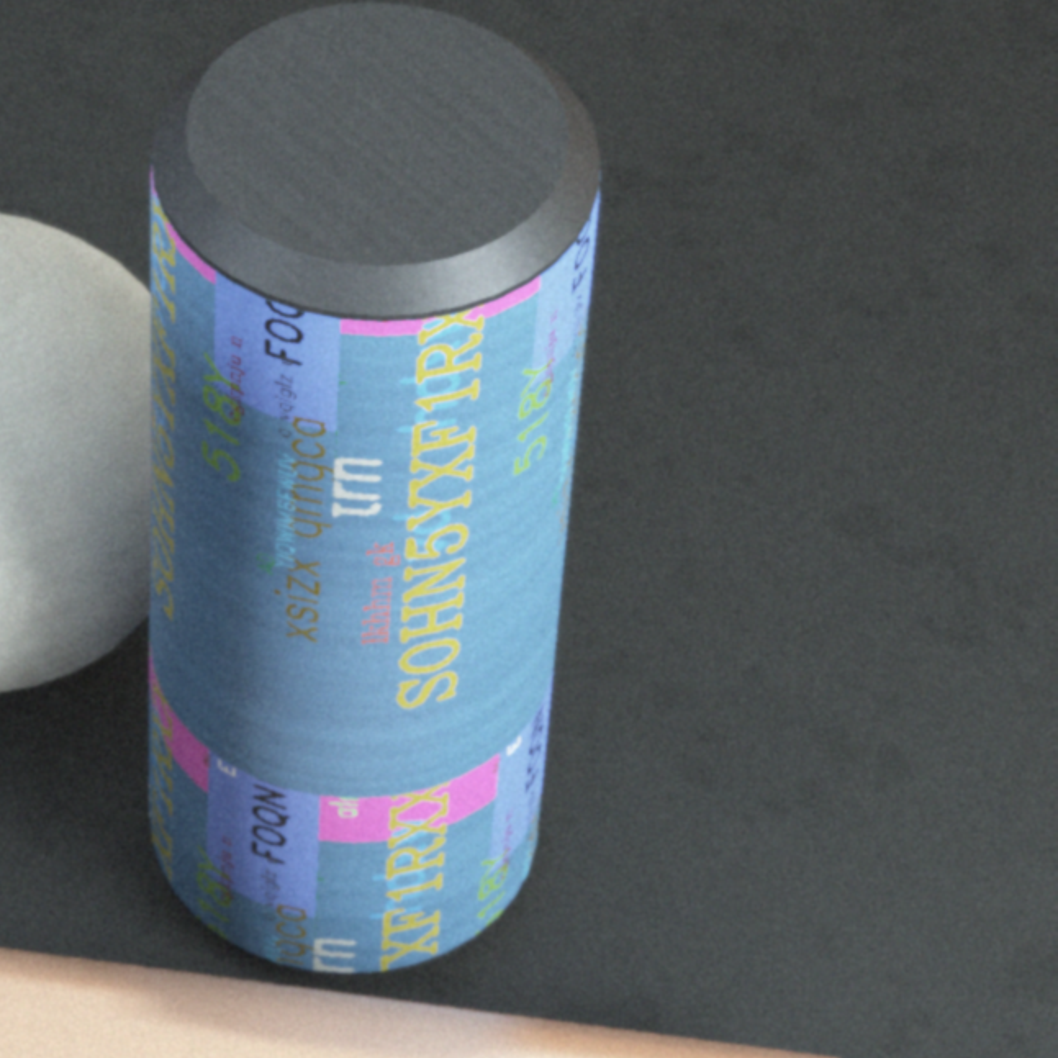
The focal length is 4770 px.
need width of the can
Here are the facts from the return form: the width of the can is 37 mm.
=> 37 mm
